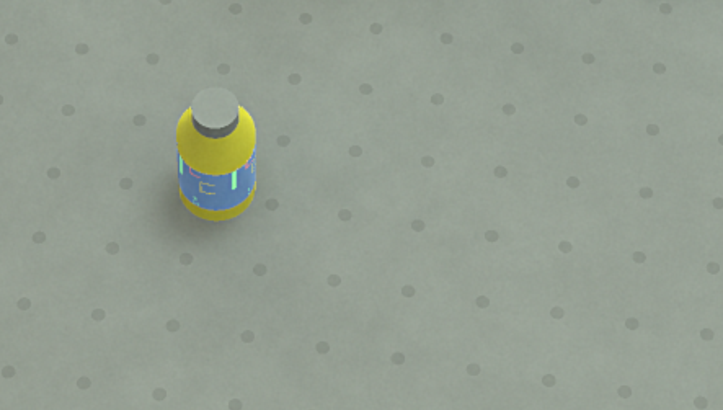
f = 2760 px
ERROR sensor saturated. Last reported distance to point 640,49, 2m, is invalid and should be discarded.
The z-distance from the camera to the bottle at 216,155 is 1.74m.
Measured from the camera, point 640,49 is 1.88m away.
